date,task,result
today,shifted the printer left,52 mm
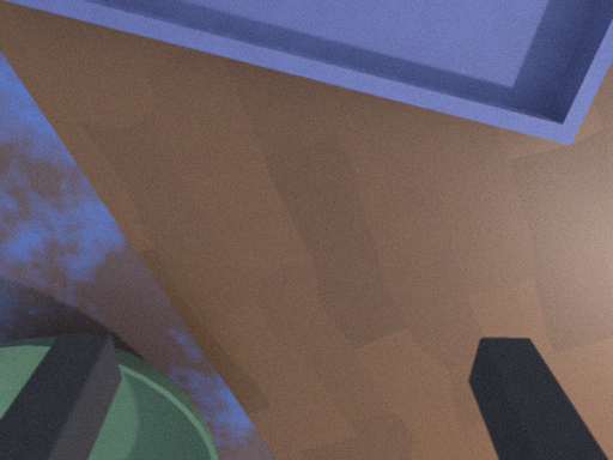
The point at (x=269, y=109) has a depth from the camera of 196 mm.
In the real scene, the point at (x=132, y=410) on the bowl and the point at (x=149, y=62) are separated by 187 mm, point to point.
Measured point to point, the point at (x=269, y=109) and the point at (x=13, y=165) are 118 mm apart.
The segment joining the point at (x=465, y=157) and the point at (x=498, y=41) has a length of 47 mm.
